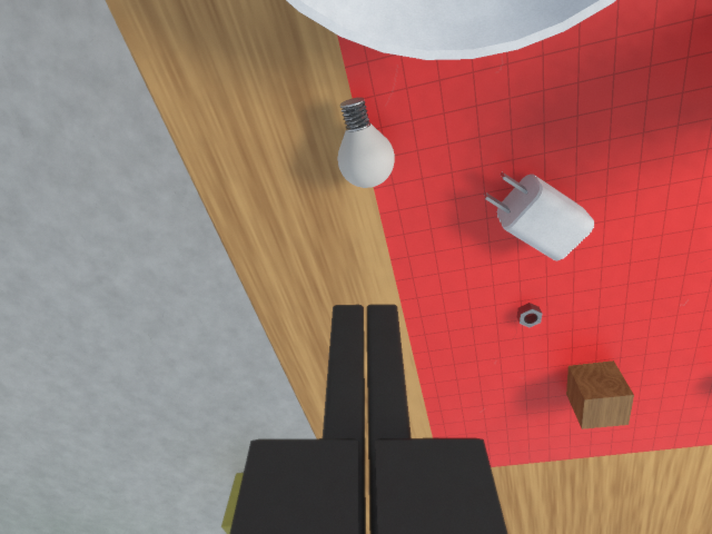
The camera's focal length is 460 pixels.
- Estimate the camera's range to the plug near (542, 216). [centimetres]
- 22.1 cm
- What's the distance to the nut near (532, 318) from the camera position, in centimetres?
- 28.4 cm
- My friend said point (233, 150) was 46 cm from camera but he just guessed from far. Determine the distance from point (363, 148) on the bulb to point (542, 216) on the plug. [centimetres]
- 9.3 cm
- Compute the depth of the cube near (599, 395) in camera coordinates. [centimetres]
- 28.6 cm
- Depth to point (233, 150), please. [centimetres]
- 23.5 cm
